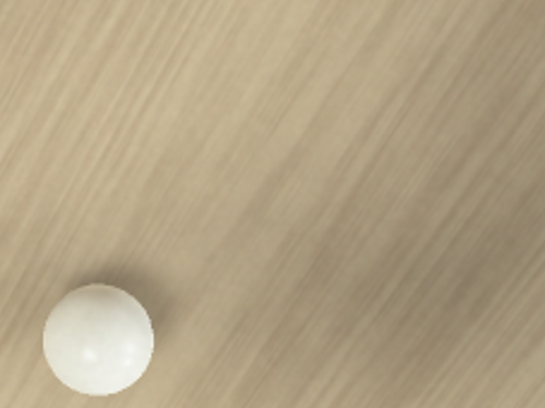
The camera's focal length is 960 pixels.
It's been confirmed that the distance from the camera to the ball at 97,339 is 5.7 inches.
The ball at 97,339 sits 5.7 inches from the camera.
